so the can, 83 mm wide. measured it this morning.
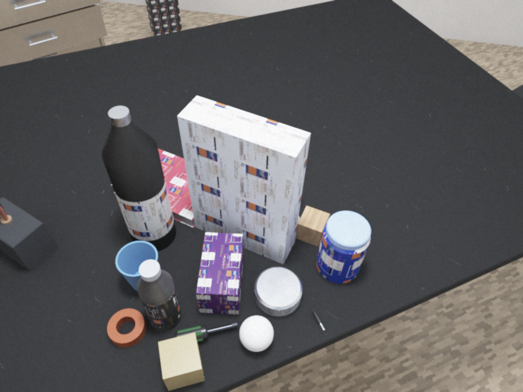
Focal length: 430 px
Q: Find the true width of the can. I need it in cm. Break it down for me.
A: Actual span ≈ 8.3 cm, as given
No estimate is needed, so the answer is 8.3 cm.
